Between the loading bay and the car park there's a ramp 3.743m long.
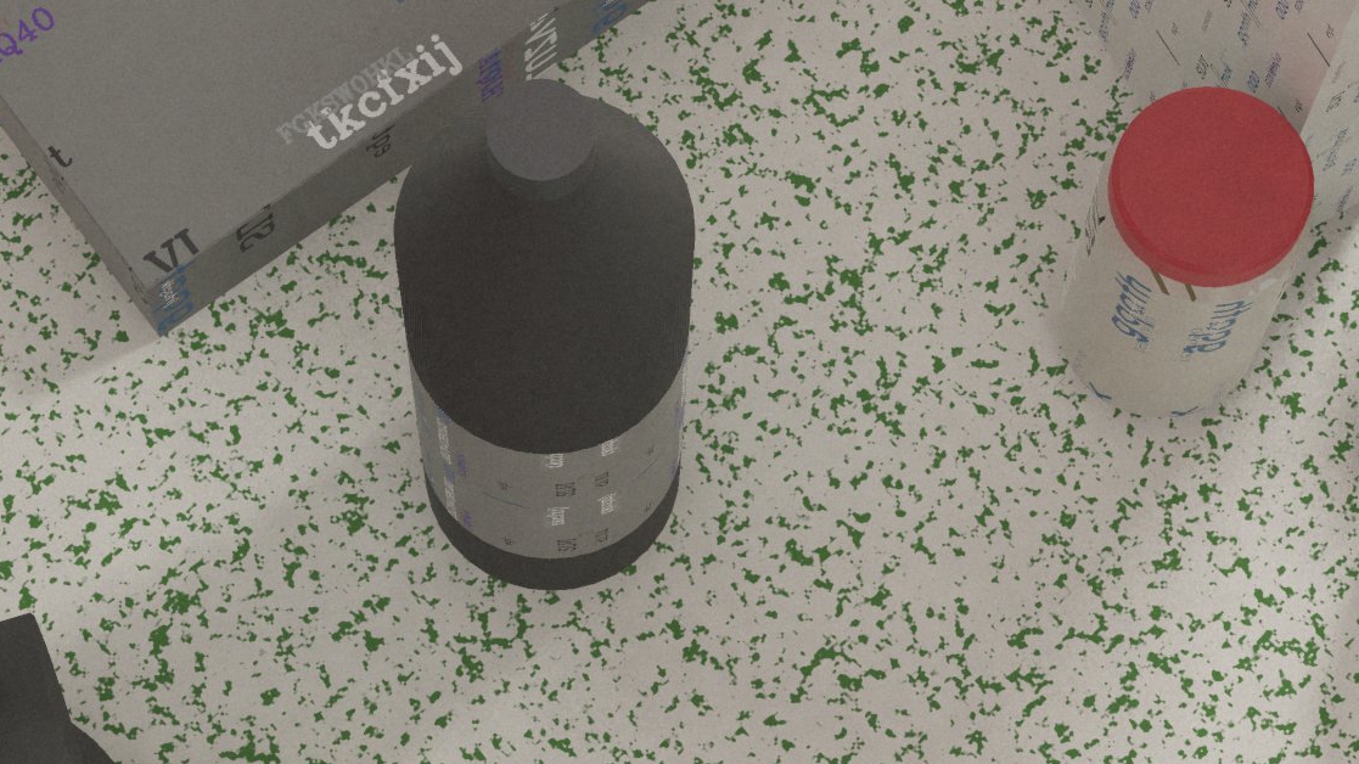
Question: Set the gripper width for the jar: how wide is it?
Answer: roughly 0.067m

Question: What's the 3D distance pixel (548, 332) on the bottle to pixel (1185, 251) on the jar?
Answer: roughly 0.232m

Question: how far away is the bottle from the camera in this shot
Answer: roughly 1.194m

